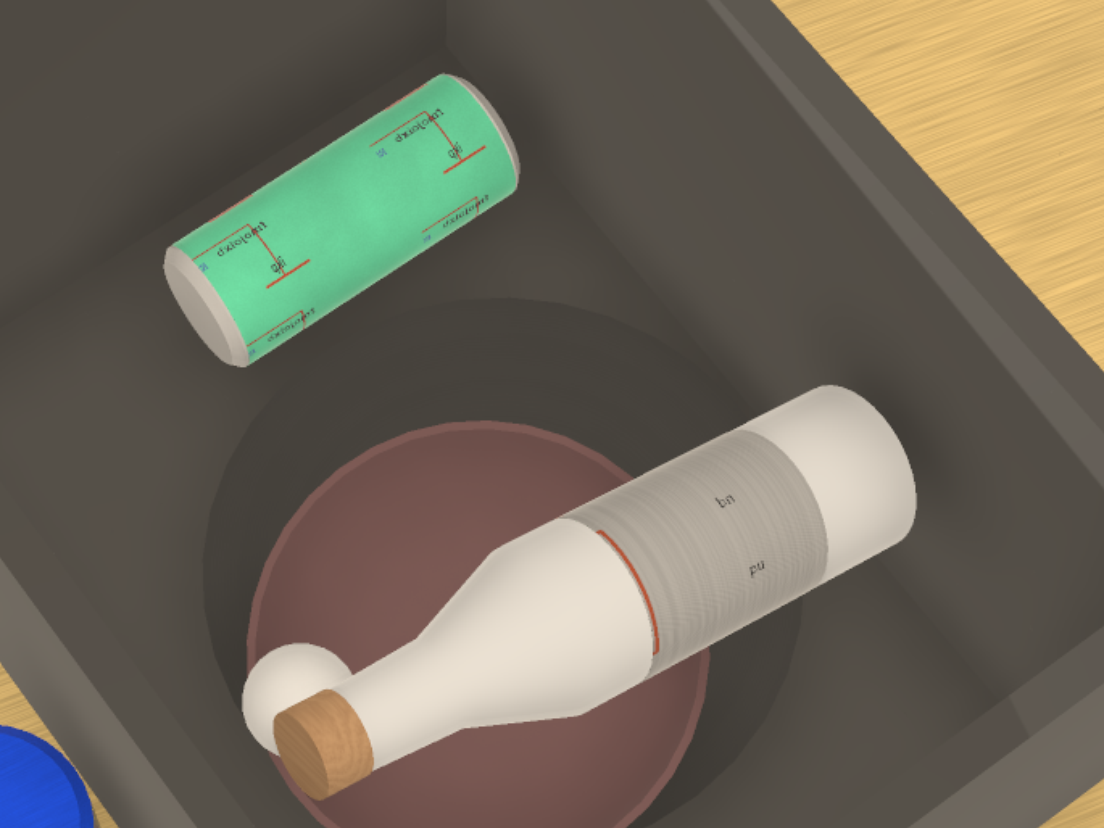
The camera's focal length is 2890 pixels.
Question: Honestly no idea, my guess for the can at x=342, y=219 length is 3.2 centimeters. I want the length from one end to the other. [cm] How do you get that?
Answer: Depth ≈ 108.2 cm
Edges: (189, 318), (498, 117)
Span in the image = √((498 - 189)² + (318 - 117)²) = 369 px
True span = depth × span in the image / focal length = 108.2 × 369 / 2890 = 13.8 cm
